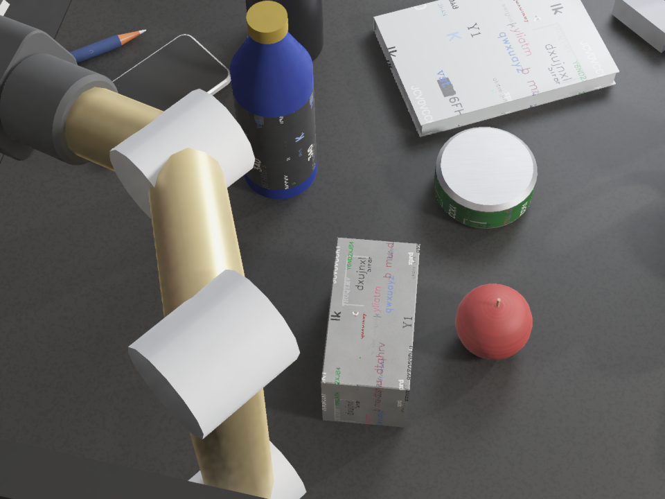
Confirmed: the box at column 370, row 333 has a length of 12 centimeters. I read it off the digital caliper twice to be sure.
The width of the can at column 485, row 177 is 7 centimeters.
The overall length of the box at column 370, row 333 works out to 12 centimeters.
